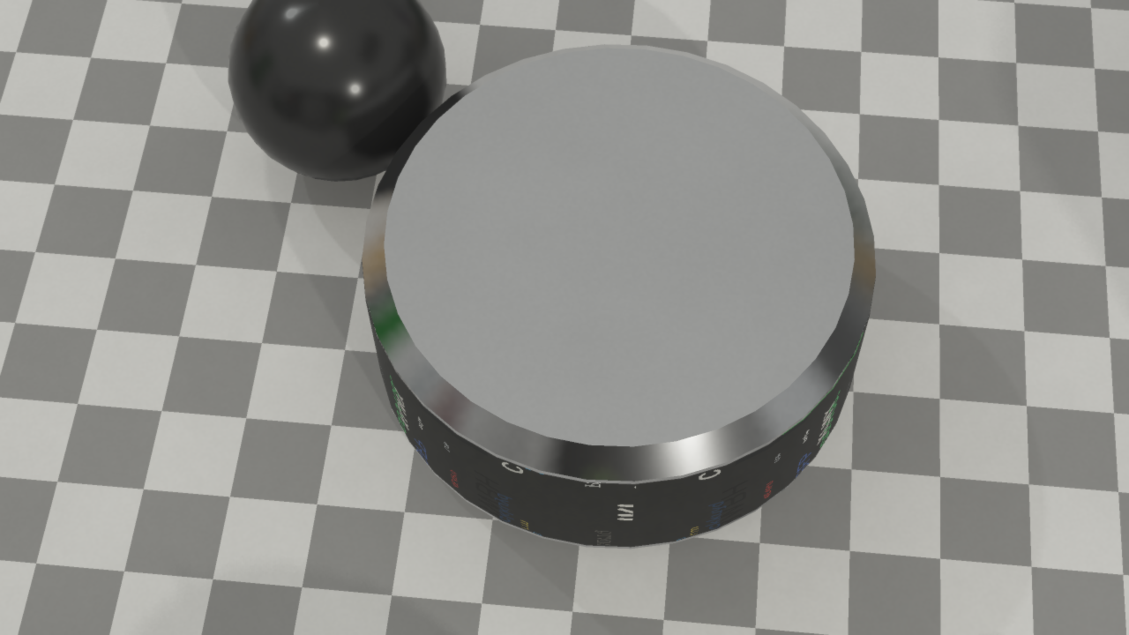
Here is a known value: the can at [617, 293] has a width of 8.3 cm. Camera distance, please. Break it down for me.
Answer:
Physical size = 8.3 cm (your figure)
Opposite edges: (370, 323), (875, 267)
Size in pixels = sqrt((875 - 370)^2 + (323 - 267)^2) = 508 px
Focal length: about 1820 px
Depth = focal length * physical size / size in pixels = 1820 * 8.3 / 508 = 29.7 cm
